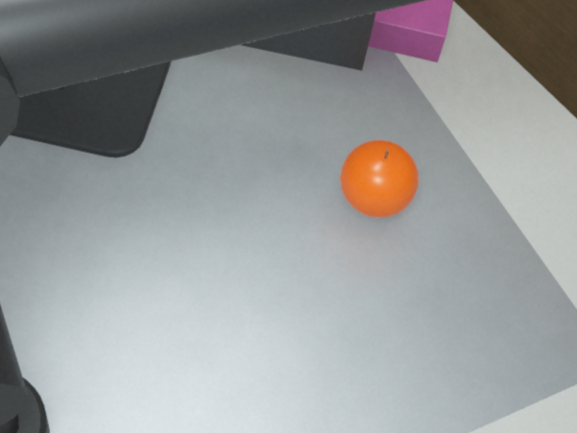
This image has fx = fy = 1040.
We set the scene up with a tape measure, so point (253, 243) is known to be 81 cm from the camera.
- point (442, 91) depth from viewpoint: 91 cm
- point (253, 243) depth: 81 cm
